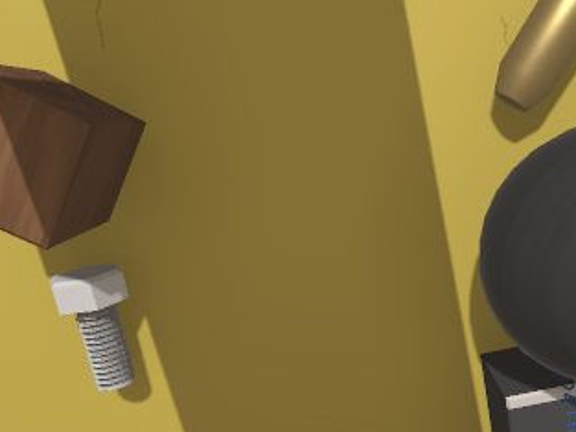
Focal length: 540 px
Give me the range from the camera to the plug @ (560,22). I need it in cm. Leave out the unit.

13.5

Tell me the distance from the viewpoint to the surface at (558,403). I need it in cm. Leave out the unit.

13.7

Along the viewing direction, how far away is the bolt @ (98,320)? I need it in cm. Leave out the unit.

16.5

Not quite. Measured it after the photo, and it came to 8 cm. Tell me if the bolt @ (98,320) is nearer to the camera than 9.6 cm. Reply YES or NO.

YES

